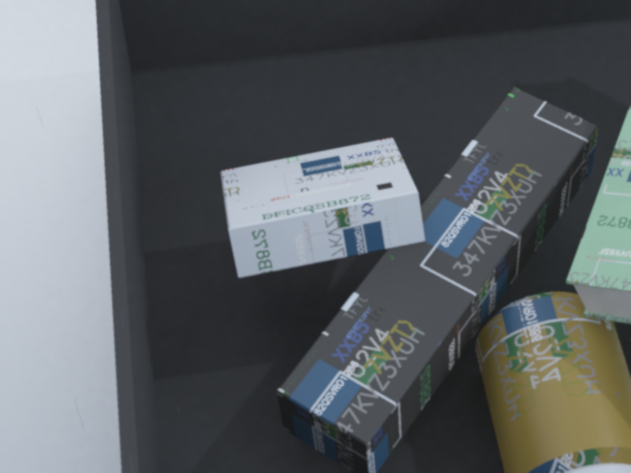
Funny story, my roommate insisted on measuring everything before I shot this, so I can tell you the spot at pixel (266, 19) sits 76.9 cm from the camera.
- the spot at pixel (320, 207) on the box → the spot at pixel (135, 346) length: 10.8 cm.
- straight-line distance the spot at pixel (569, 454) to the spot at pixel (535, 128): 16.5 cm.
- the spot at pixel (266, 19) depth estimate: 76.9 cm.
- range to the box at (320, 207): 62 cm.
